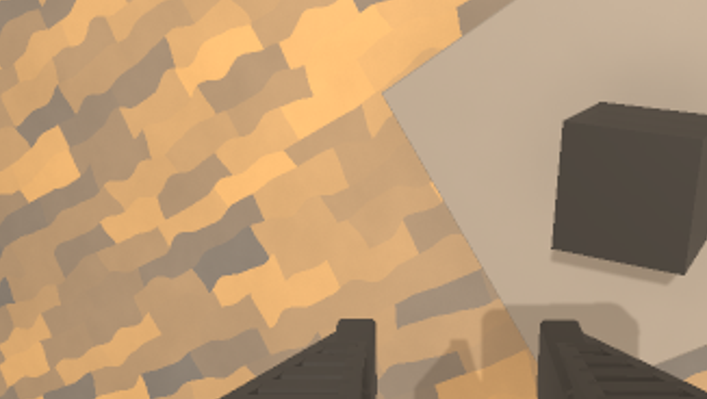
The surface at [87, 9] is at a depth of 50 centimeters.
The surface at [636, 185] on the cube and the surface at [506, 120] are 8 centimeters apart.
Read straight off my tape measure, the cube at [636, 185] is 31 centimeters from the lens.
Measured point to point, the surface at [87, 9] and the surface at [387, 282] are 25 centimeters apart.
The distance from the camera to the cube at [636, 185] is 31 centimeters.
